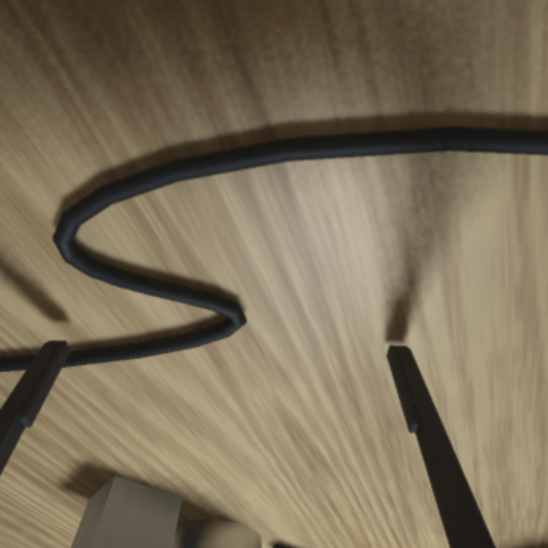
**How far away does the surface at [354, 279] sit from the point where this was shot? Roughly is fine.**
The surface at [354, 279] is at a depth of 12 cm.

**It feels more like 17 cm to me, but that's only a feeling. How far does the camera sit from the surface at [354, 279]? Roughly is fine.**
The camera sees the surface at [354, 279] at a depth of 12 cm.

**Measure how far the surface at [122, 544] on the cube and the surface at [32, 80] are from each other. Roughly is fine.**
Taking depth into account, the surface at [122, 544] on the cube and the surface at [32, 80] are 21 cm apart.

